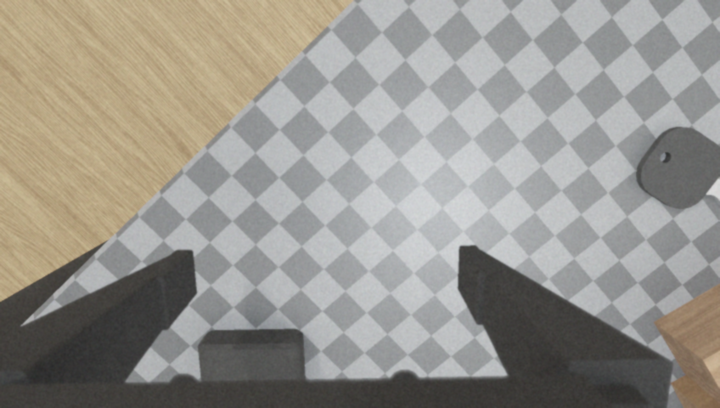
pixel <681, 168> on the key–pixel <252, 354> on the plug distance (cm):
17.3
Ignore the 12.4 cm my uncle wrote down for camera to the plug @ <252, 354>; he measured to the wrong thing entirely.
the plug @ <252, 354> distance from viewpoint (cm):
17.7
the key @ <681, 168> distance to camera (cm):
17.4
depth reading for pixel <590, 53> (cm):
16.8
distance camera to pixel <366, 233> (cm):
18.2
